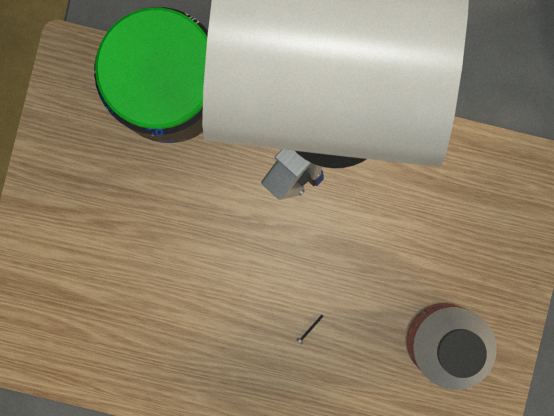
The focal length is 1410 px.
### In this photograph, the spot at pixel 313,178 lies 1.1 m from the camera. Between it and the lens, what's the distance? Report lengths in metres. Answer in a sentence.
Along the camera's viewing axis, the spot at pixel 313,178 is 1.1 m out.

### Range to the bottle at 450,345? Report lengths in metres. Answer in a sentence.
The bottle at 450,345 has a depth from the camera of 1.106 m.

